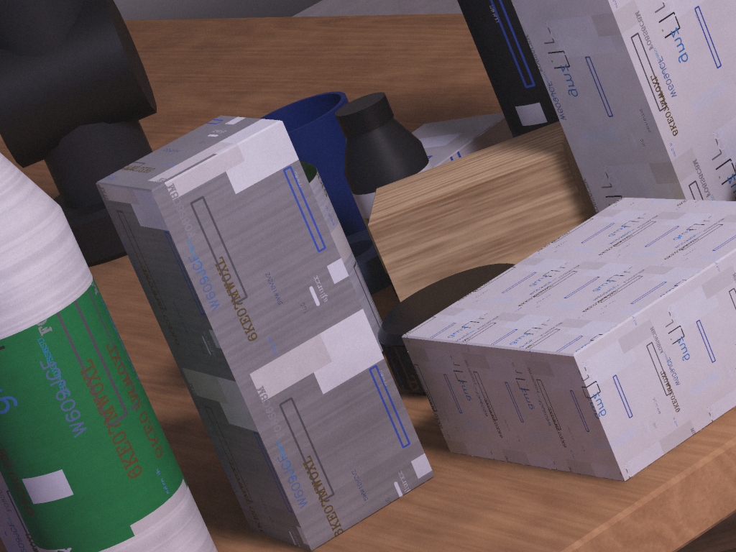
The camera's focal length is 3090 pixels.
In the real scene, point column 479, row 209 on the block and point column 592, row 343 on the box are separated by 0.3 metres, point to point.
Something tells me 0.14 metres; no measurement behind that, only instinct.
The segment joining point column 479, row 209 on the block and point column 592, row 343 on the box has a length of 0.3 metres.
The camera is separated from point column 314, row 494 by 1.42 metres.
